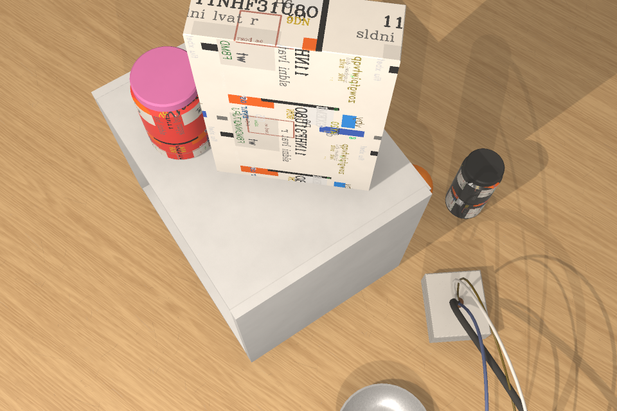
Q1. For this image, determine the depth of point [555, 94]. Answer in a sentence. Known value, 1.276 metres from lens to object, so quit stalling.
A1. The depth is 1.276 metres.

